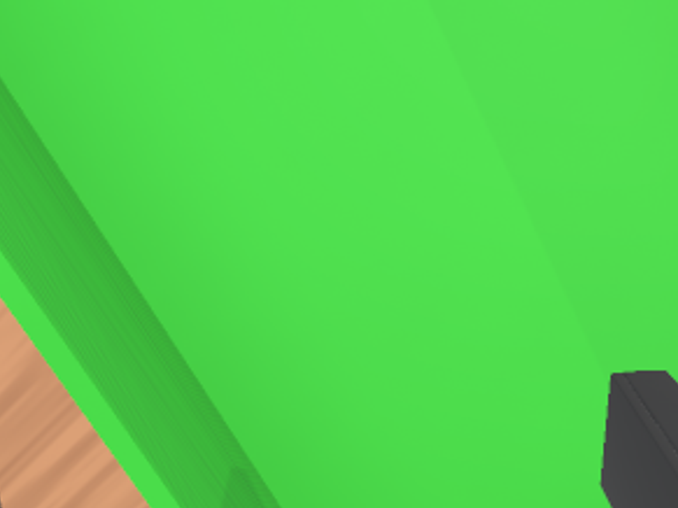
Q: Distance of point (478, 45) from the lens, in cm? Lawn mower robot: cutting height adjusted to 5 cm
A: 16 cm
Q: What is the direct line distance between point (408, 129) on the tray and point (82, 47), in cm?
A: 7.5 cm
